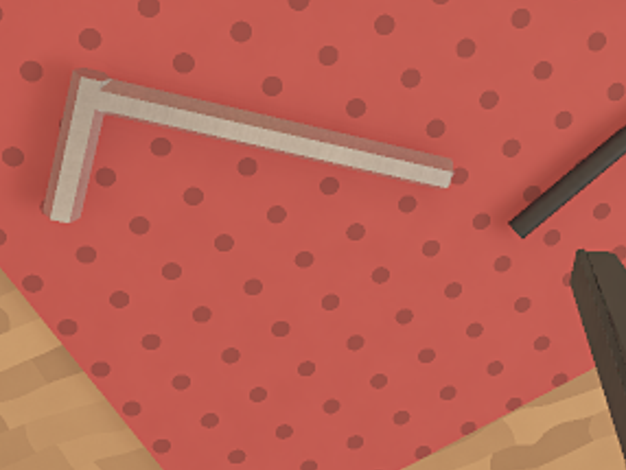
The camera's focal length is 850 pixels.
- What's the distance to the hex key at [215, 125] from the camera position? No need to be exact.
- Approximately 18 centimeters.
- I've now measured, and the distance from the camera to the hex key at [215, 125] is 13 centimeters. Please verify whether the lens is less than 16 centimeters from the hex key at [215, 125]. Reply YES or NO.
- YES
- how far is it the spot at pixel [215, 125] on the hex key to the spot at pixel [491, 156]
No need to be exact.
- Straight line: 5 centimeters.
